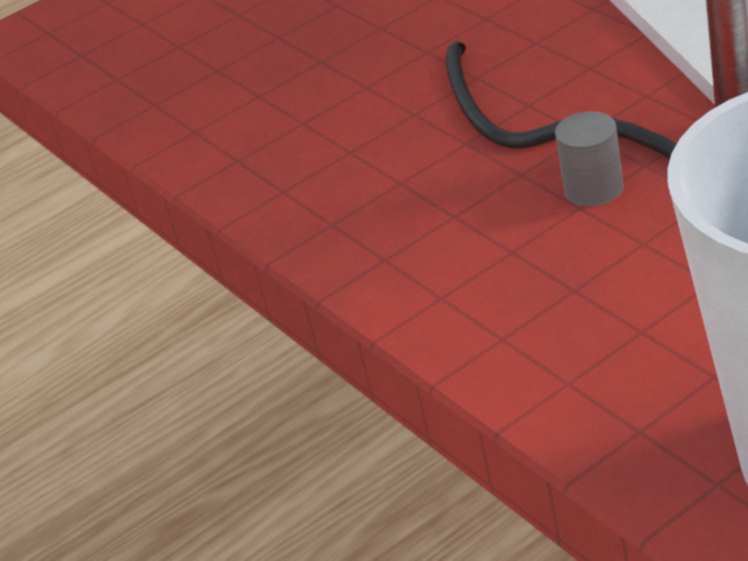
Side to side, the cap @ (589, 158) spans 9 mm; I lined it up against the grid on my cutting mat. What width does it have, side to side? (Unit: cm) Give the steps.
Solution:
True size ≈ 0.9 cm (given)
There's nothing to calculate: the width is 0.9 cm.
